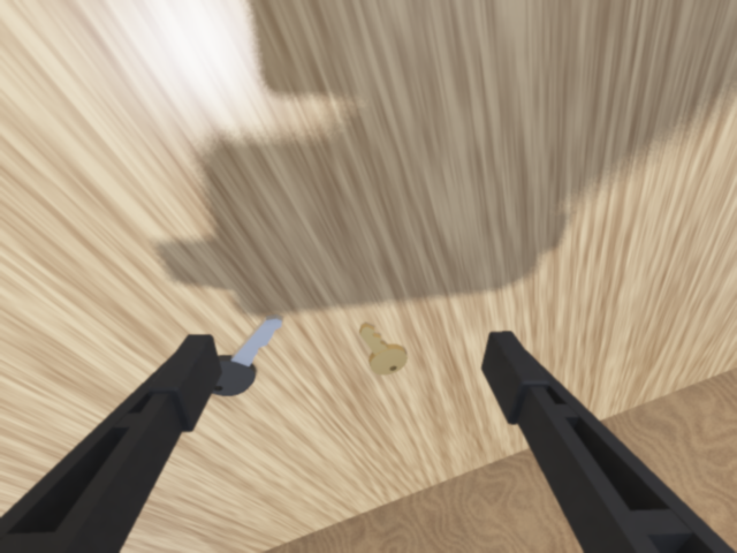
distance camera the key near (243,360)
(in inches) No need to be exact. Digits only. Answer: 6
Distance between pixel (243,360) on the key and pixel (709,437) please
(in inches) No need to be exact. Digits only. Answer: 26
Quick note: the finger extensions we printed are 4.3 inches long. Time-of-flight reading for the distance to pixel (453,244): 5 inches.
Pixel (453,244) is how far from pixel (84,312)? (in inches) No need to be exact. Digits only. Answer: 5
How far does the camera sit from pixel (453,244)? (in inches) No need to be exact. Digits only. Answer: 5
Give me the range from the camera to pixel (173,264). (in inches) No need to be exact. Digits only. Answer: 4
